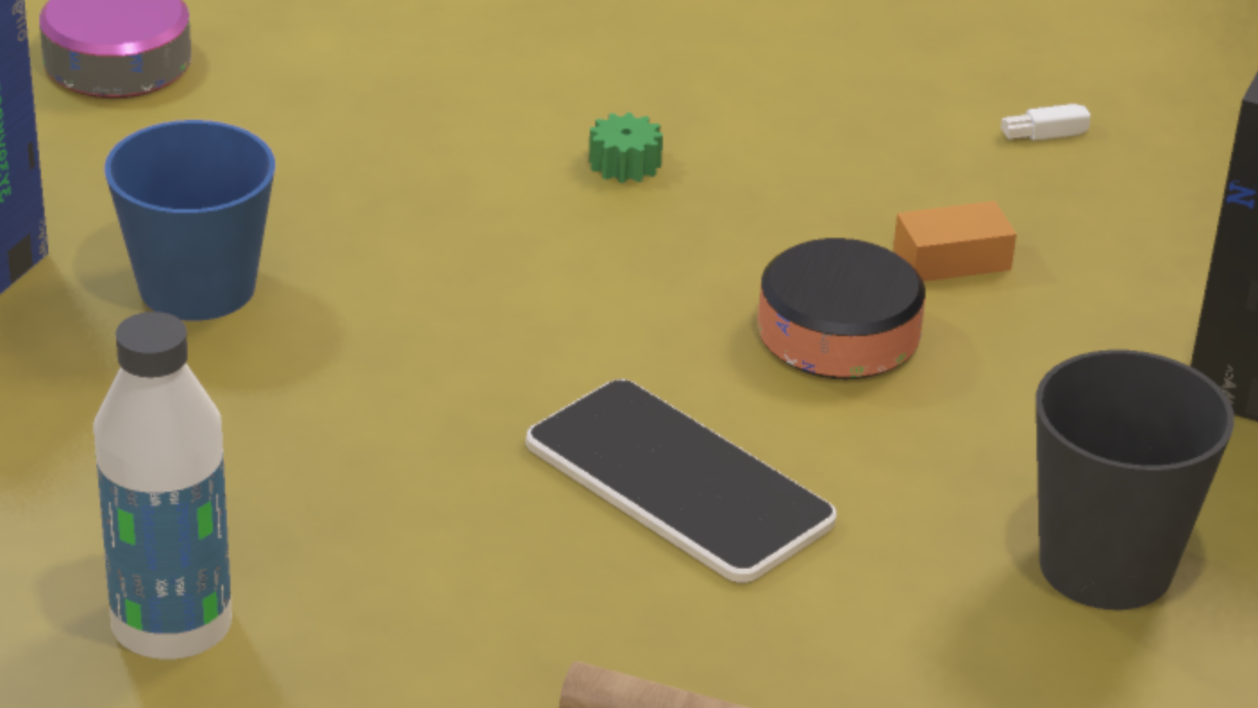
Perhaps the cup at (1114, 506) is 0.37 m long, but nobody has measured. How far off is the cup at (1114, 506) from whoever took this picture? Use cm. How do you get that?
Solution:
True size ≈ 12.0 cm
Edges: (1134, 351), (1134, 606)
Size in the image = 606 - 351 = 255 px
Focal length ≈ 3110 px
Depth = focal length * true size / size in the image = 3110 * 12.0 / 255 = 146.4 cm
